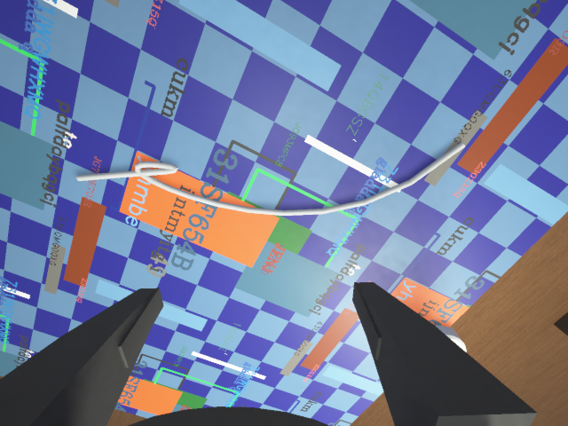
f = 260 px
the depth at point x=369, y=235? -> Approximately 329 mm
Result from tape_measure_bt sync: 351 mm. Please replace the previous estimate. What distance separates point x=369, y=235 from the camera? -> 351 mm
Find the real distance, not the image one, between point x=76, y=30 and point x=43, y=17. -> Approximately 32 mm
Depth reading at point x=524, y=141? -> Approximately 303 mm
